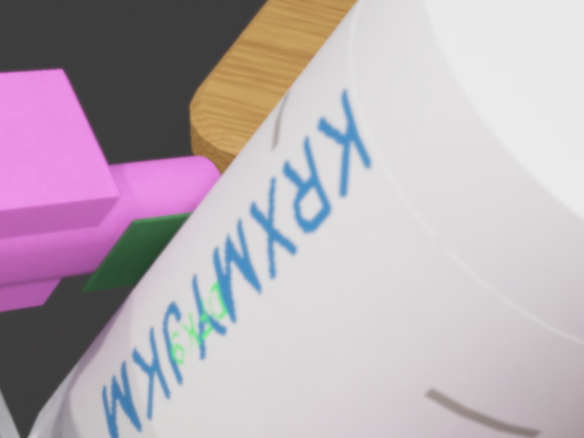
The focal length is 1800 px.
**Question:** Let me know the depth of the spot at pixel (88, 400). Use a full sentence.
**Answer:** The depth of the spot at pixel (88, 400) is 25.1 cm.

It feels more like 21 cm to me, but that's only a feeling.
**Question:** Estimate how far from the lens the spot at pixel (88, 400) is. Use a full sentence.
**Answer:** Seen from the camera, the spot at pixel (88, 400) lies at a depth of 25.1 cm.

